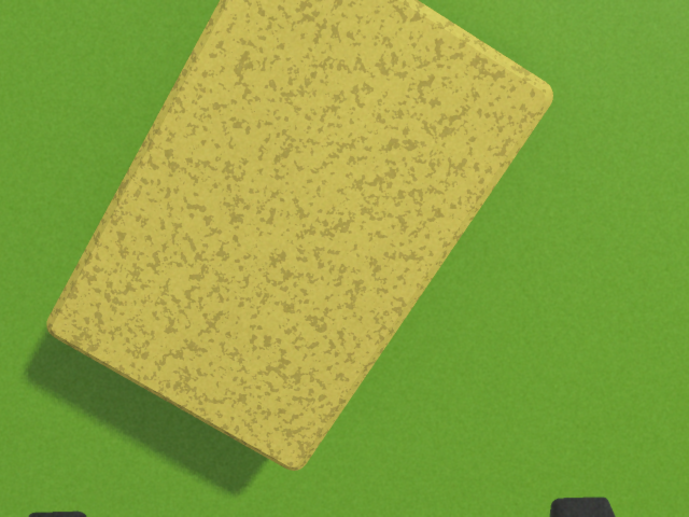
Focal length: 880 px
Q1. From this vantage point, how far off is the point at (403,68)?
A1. Roughly 187 millimeters from the viewpoint.

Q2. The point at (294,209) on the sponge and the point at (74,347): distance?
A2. Roughly 64 millimeters.

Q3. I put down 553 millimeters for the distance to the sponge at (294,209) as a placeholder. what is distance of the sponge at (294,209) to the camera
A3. 197 millimeters, roughly.

